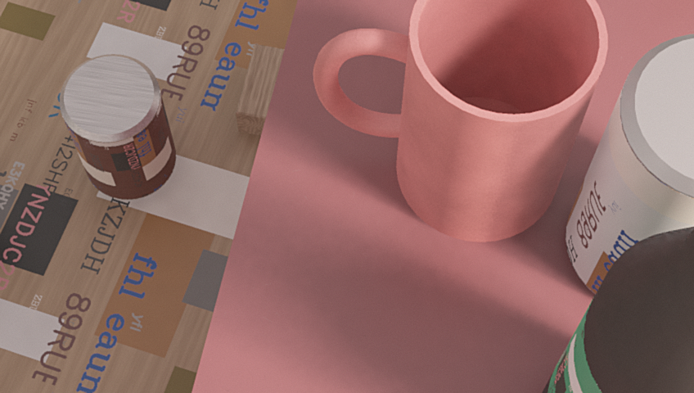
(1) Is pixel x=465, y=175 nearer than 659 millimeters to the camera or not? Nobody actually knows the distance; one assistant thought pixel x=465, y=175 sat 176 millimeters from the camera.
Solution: Yes
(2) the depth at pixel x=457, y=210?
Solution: 516 millimeters
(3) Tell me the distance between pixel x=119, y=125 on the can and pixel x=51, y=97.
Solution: 160 millimeters
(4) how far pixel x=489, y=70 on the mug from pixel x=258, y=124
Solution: 491 millimeters
